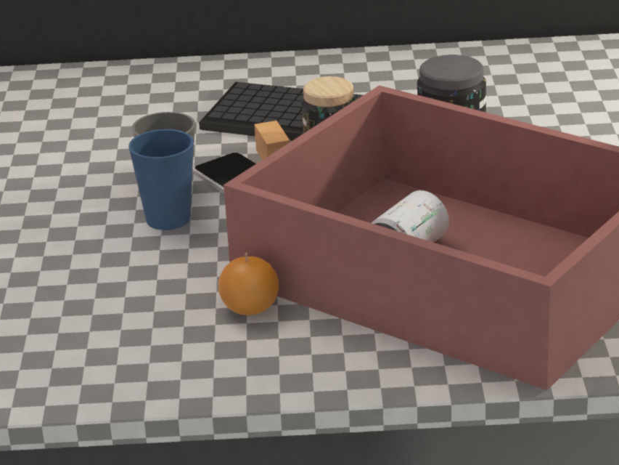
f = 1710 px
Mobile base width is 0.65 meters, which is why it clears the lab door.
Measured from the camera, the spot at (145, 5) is 2.44 meters away.
